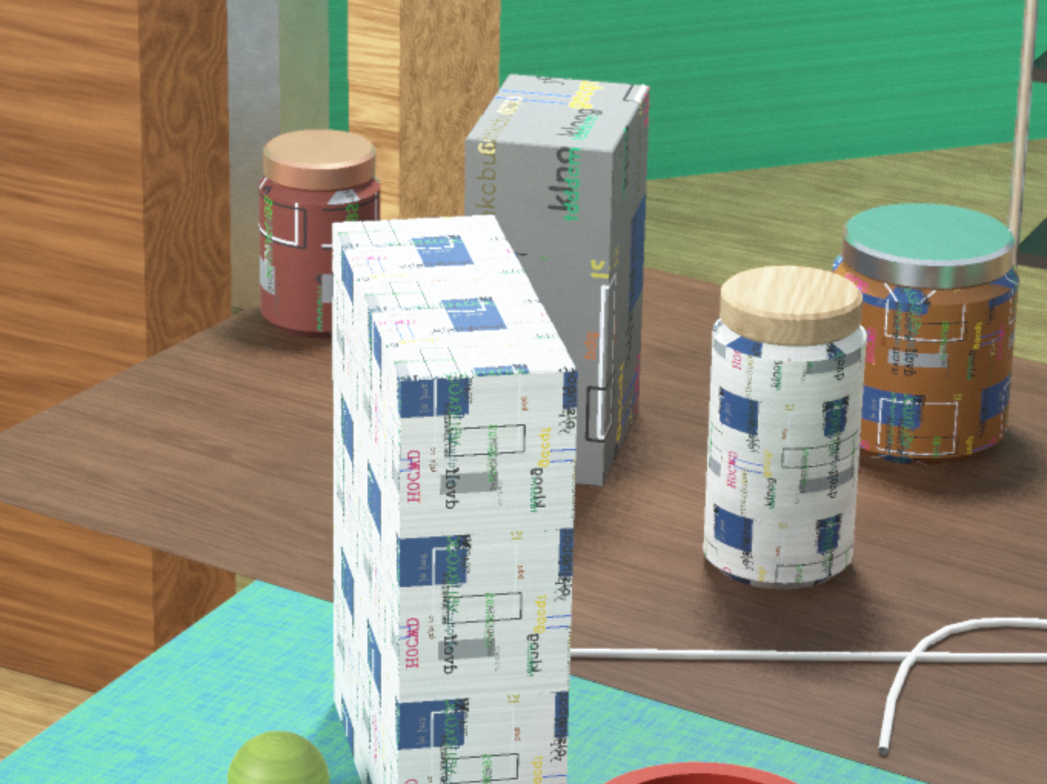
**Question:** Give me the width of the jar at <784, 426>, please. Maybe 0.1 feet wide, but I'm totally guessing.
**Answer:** 0.2 feet

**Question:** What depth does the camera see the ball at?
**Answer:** 4.8 feet

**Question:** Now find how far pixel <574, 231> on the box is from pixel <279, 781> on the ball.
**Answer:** 1.2 feet

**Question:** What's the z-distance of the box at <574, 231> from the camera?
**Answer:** 5.7 feet

